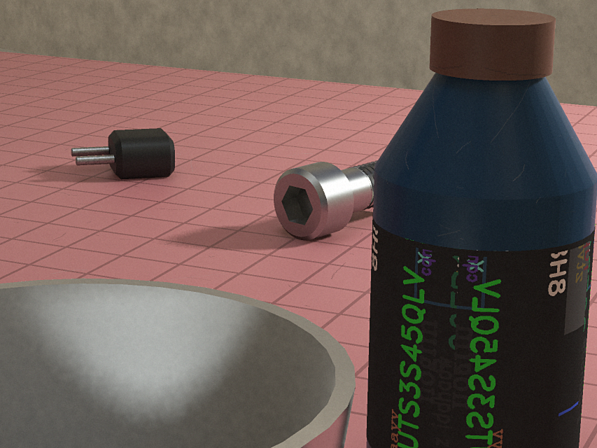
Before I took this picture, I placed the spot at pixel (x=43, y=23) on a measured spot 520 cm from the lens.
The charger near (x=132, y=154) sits 76 cm from the camera.
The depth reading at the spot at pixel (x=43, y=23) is 520 cm.
